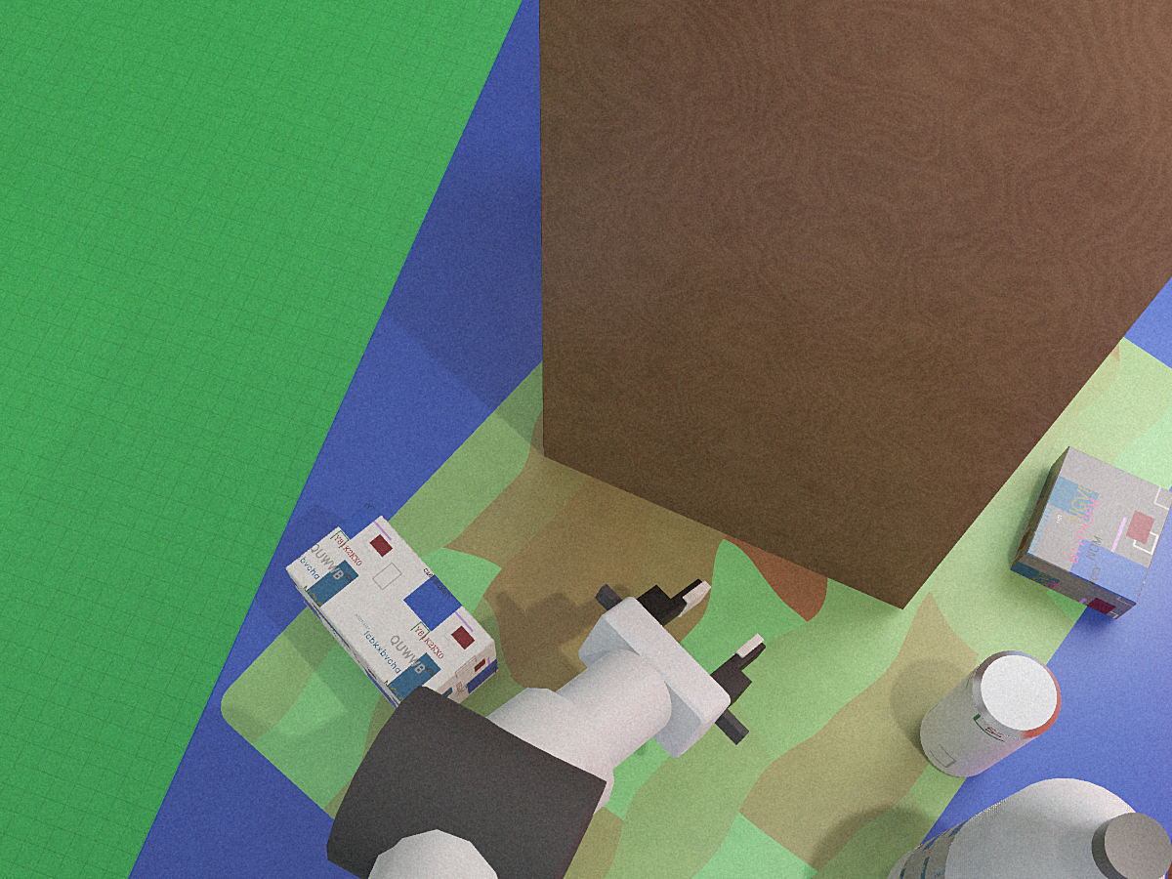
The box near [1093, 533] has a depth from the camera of 0.953 m.
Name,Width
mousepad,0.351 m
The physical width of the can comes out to 0.051 m.
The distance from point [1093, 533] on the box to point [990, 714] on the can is 0.214 m.
